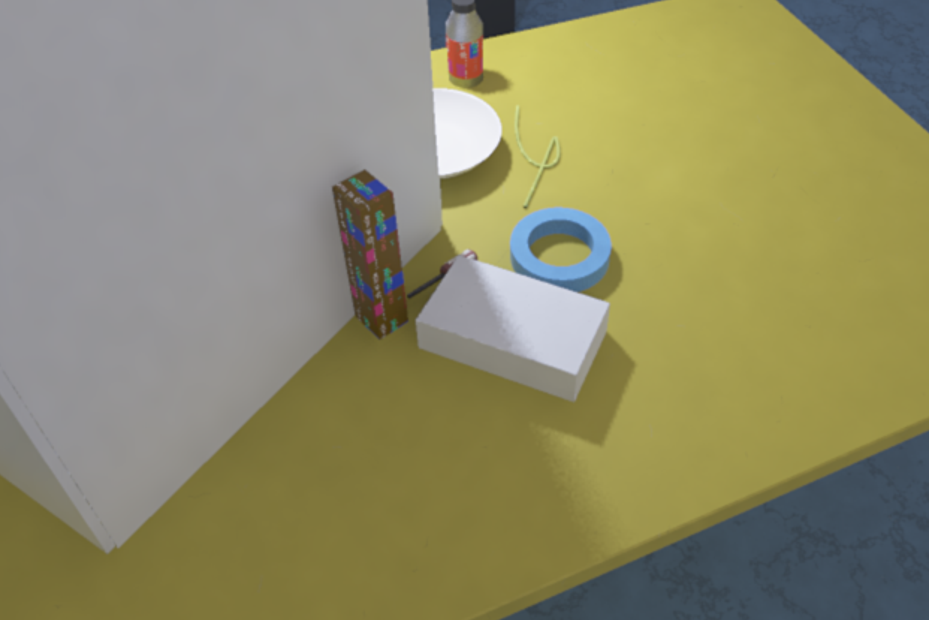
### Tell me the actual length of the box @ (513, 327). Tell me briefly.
Around 18.1 centimetres, longest side.

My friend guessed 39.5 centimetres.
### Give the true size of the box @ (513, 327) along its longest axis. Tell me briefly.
It's 18.1 centimetres long.

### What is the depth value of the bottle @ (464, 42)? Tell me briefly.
Approximately 123.4 centimetres.

